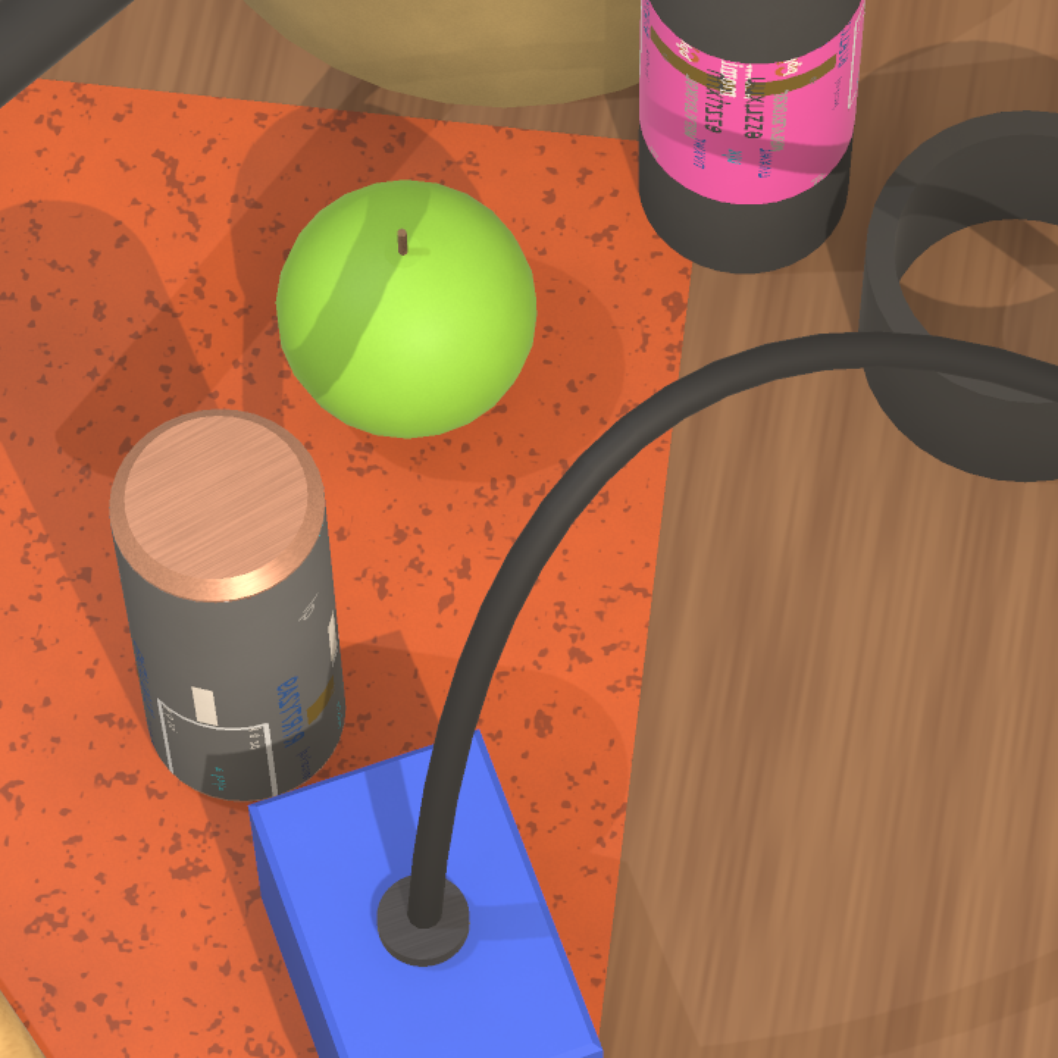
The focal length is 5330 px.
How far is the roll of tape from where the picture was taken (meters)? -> 1.5 meters
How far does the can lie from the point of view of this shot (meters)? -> 1.31 meters
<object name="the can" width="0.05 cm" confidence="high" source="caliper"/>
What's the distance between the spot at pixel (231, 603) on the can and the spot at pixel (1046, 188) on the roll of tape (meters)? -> 0.3 meters
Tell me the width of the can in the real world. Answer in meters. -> That 0.05 cm doesn't fit this picture. I'd estimate 0.05 meters.
